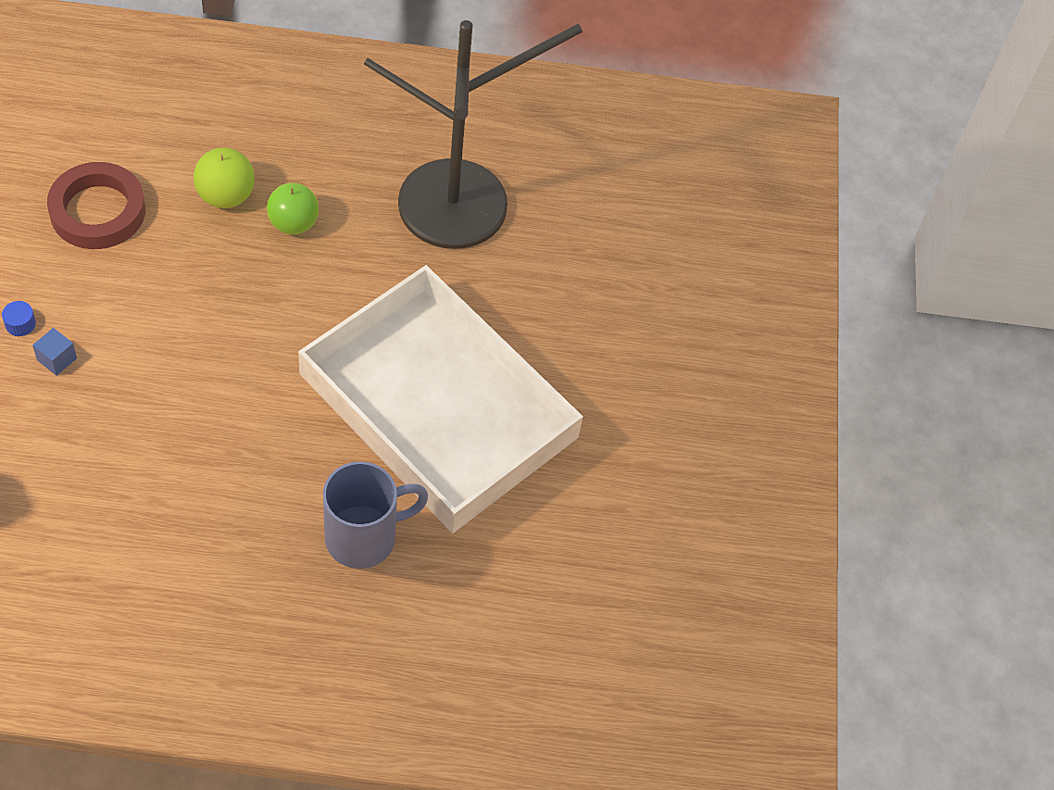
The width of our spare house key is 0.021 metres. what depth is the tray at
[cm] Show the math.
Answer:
Real span ≈ 27.5 cm
Endpoints: (359, 310), (522, 480)
Span in pixels = √((522 − 359)² + (480 − 310)²) = 236 px
Focal length ≈ 1700 px
Distance from the camera = focal length × real span ÷ span in pixels = 1700 × 27.5 ÷ 236 = 198.1 cm
